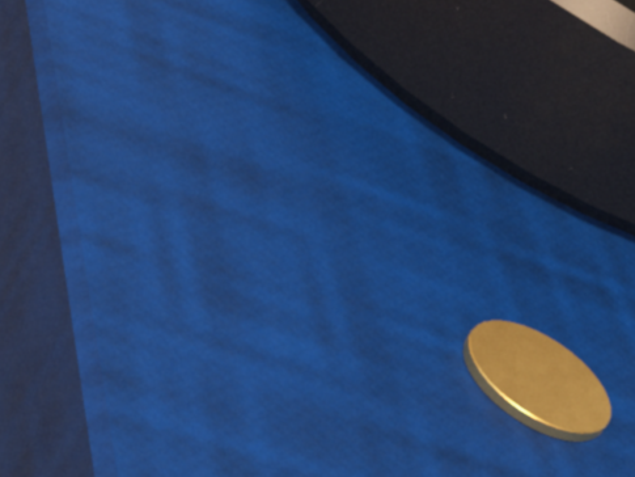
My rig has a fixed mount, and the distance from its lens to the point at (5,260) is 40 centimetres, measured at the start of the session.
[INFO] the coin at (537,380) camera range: 41 centimetres
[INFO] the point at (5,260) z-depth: 40 centimetres
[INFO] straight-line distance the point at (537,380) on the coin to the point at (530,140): 6 centimetres
